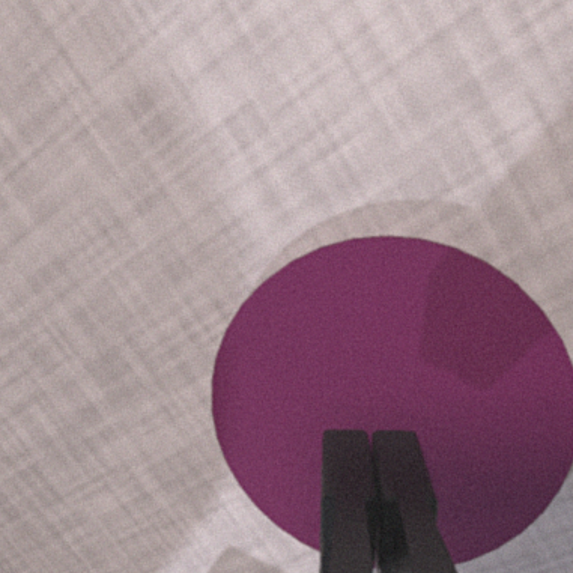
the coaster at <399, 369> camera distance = 114 mm
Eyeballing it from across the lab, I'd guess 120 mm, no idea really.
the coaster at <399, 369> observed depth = 114 mm
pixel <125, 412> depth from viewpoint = 142 mm
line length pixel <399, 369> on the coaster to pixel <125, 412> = 78 mm
